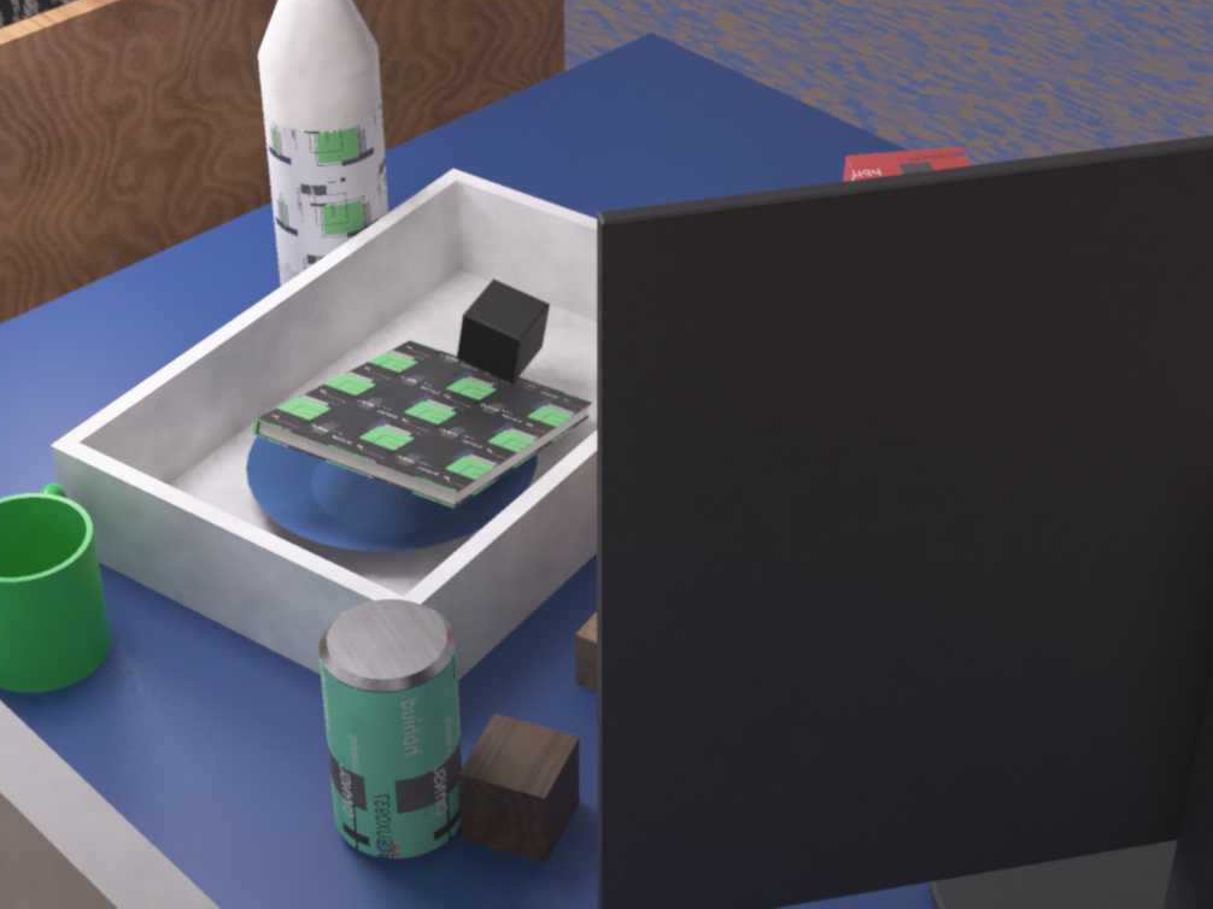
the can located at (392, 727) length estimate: 0.133 metres
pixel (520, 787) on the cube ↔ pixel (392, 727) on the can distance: 0.077 metres
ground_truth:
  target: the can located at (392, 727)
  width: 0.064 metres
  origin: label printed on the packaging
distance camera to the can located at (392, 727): 1.101 metres
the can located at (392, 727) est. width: 0.064 metres
